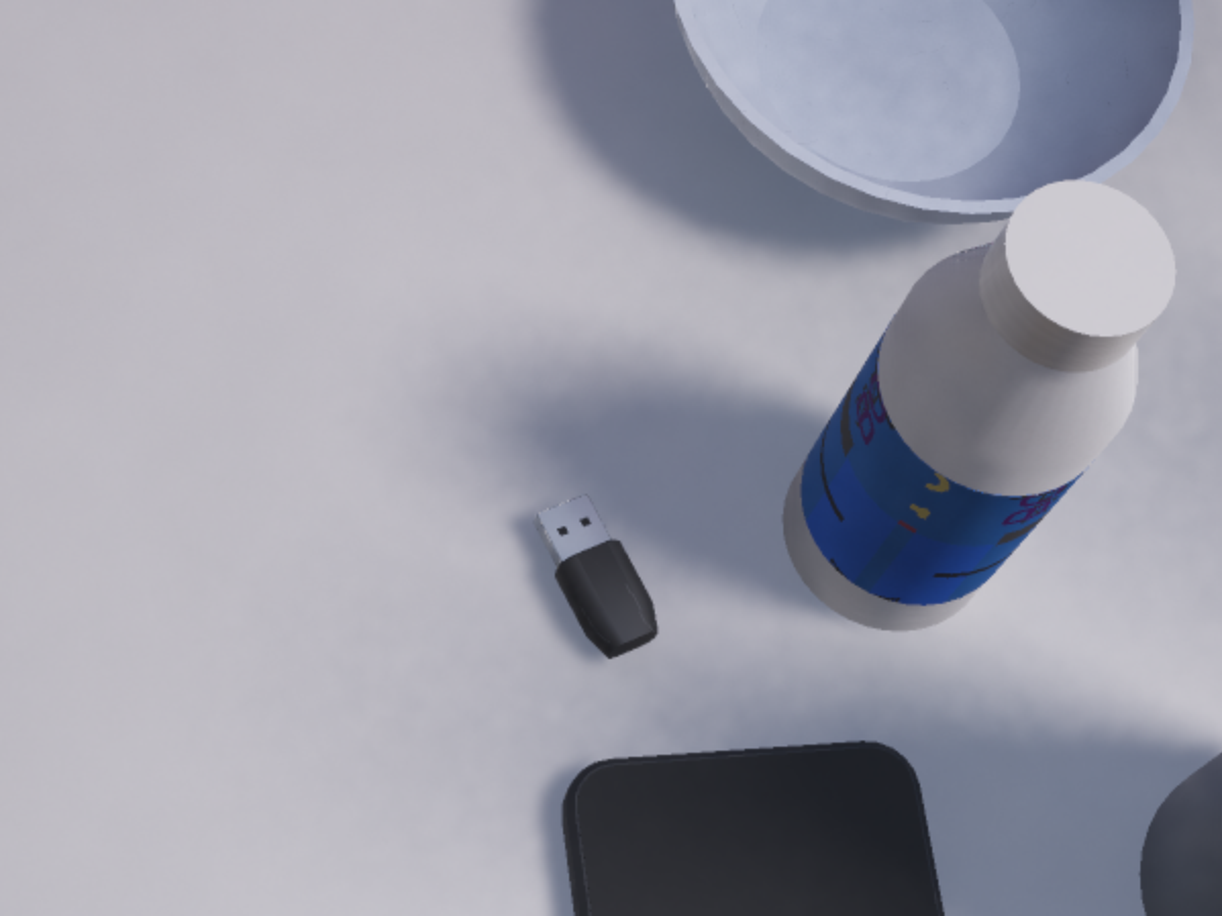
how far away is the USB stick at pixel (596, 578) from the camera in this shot 48 centimetres.
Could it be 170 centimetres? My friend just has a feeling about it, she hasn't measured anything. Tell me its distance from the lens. 48 centimetres.
